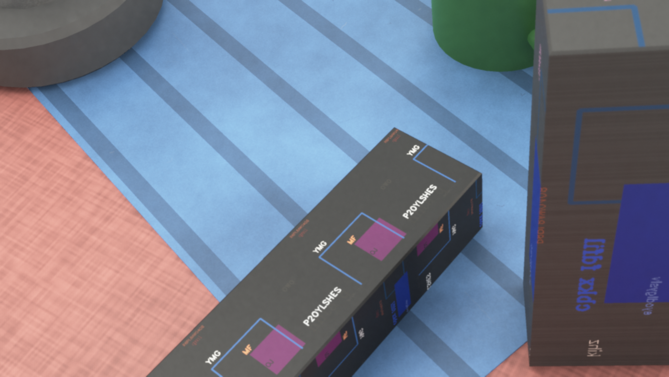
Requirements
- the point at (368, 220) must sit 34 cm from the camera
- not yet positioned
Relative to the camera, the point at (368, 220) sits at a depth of 39 cm.
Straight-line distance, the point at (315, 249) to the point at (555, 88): 15 cm.
